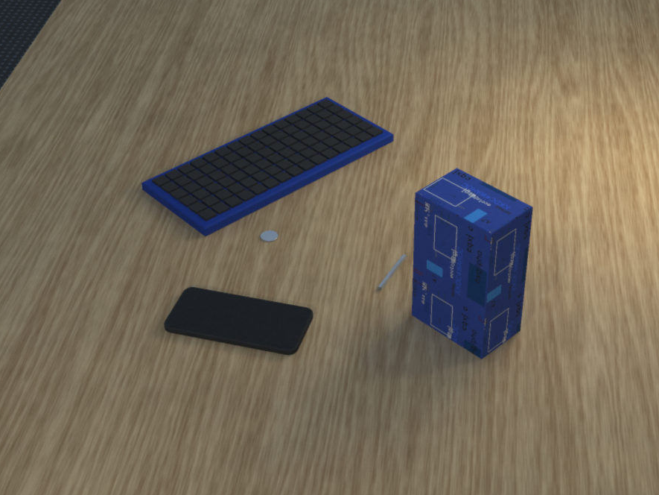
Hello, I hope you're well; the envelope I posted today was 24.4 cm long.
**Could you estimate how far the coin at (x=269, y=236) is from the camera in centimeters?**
Around 137.1 centimetres.

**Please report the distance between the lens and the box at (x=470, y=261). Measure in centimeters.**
Approximately 114.5 centimetres.

